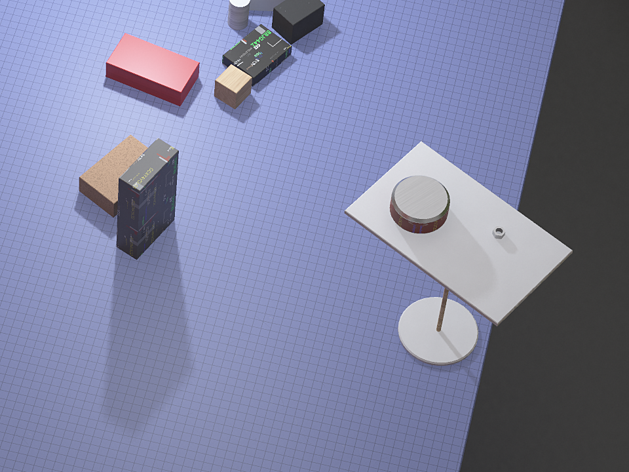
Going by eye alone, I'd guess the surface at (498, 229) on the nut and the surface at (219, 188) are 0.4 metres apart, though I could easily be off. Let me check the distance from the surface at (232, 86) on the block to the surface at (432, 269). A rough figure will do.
That's roughly 0.6 metres.
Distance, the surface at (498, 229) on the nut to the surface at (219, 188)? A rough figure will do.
They're about 0.5 metres apart.
